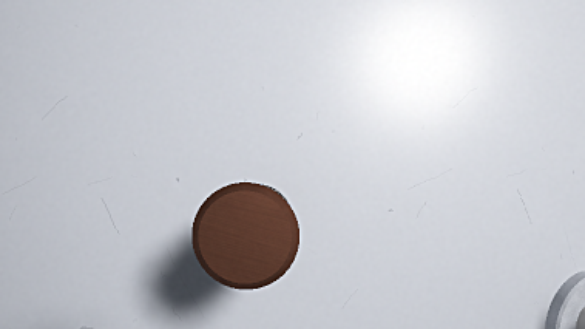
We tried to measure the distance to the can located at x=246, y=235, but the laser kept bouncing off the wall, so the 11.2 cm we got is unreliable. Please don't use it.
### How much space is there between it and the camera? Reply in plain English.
20.1 cm.

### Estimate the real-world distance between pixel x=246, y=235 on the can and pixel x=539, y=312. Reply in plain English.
It's about 30.6 cm.

